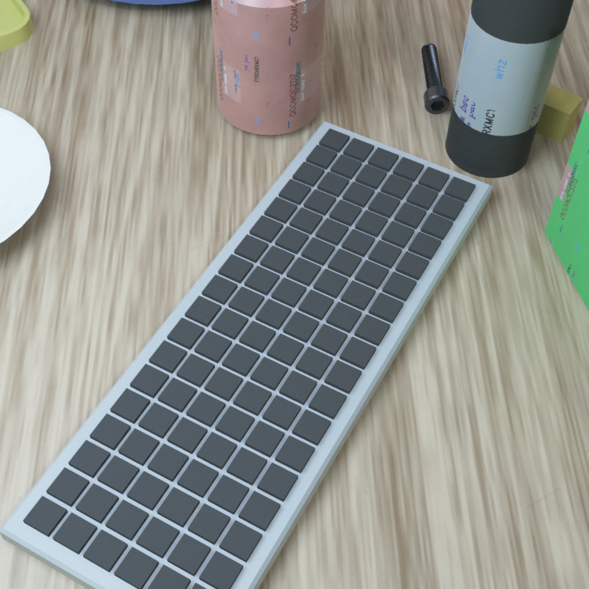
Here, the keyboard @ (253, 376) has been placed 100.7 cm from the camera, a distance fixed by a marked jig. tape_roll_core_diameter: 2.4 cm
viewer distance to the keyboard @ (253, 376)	100.7 cm
